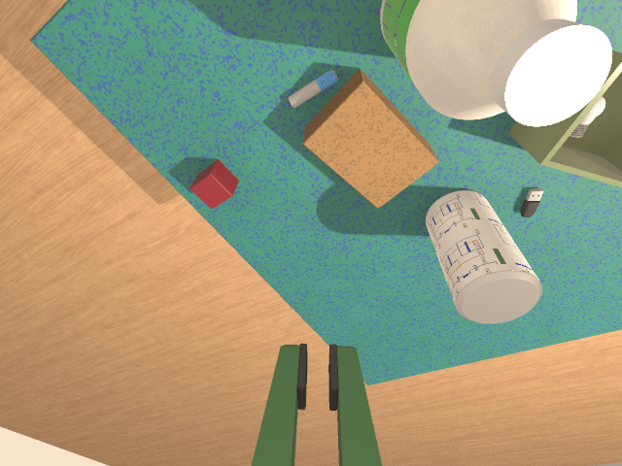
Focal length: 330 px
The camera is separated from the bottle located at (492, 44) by 11.8 centimetres.
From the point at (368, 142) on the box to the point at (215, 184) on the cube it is 14.9 centimetres.
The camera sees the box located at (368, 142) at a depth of 27.3 centimetres.
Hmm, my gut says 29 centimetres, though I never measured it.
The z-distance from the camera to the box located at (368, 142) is 27.3 centimetres.
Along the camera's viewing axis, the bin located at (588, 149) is 30.5 centimetres out.
